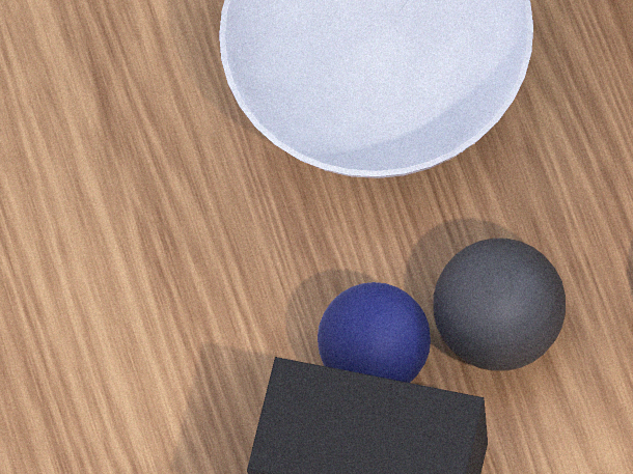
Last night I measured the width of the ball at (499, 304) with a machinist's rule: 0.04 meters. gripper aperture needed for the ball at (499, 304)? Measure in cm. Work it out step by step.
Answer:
Physical span = 4.0 cm, as given
So the width is 4.0 cm.
